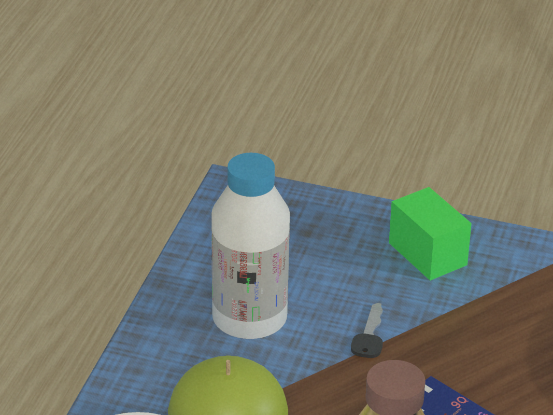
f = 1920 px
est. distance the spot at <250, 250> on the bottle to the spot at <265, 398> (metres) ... 0.123
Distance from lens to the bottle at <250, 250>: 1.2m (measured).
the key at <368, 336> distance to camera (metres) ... 1.243
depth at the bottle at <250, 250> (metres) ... 1.2
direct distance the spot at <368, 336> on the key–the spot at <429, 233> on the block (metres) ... 0.086
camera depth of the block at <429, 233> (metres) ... 1.277
